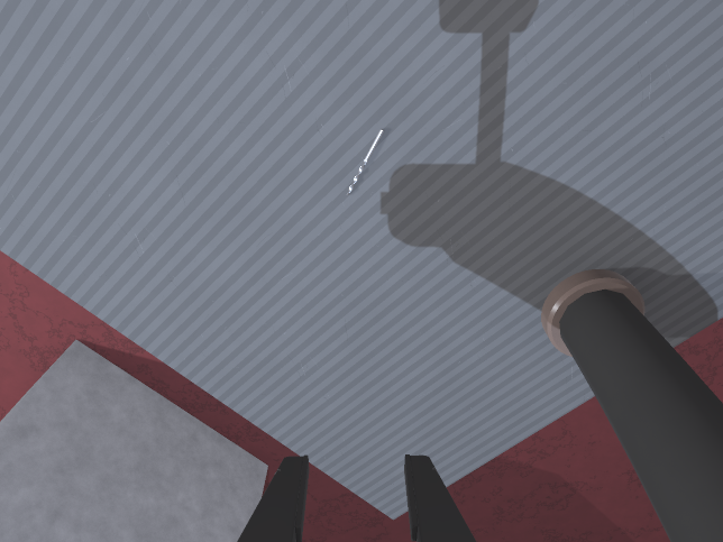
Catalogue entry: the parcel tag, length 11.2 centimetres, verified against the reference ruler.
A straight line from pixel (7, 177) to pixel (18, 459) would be 103.2 centimetres long.
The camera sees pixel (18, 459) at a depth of 113.9 centimetres.
